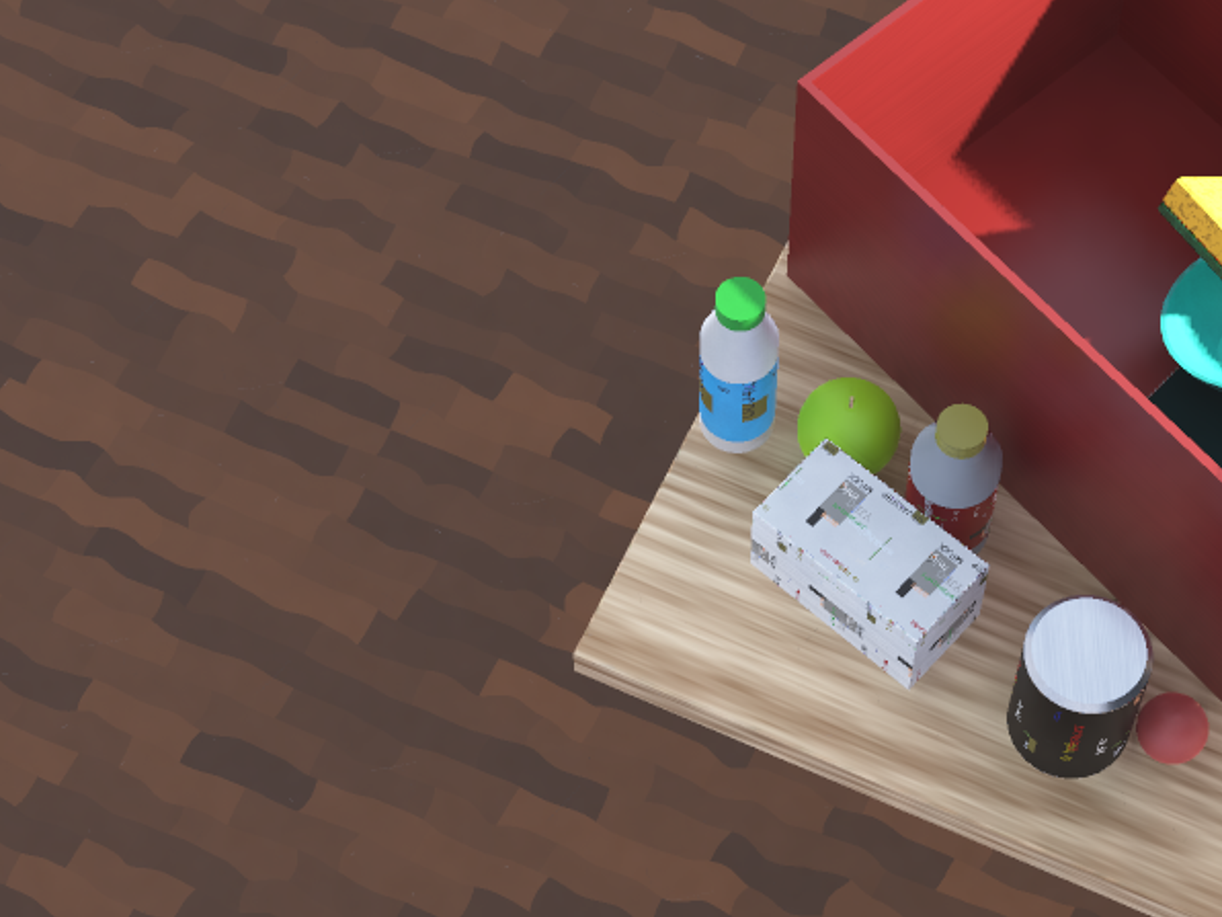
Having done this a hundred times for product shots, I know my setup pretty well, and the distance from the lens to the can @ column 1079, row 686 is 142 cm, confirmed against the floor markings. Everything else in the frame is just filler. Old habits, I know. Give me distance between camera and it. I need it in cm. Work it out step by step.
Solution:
Distance = 142.0 cm (your figure)
No estimate is needed, so the answer is 142.0 cm.
